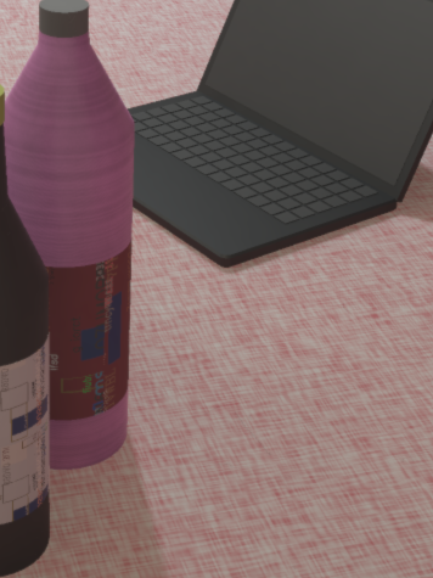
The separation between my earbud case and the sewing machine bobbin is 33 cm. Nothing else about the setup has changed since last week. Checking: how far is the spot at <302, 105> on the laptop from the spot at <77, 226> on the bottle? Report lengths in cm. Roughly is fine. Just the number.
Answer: 57
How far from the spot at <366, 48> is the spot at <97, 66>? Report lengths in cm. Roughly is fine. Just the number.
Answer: 55
